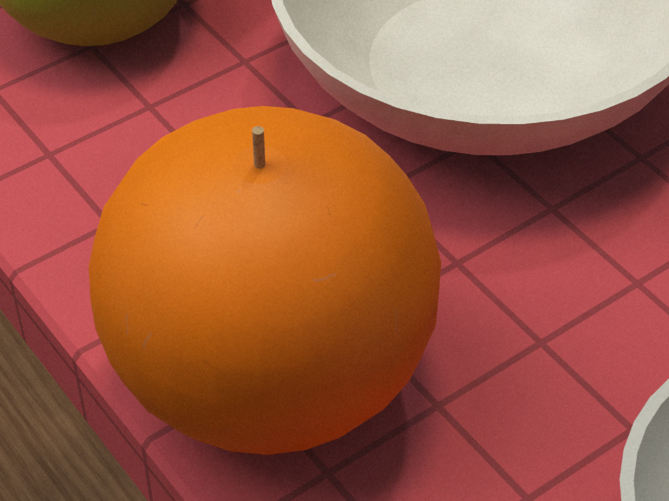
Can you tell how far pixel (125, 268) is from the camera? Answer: Around 0.338 meters.
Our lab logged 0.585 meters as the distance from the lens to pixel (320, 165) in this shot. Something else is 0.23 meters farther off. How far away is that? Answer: It works out to 0.815 meters.
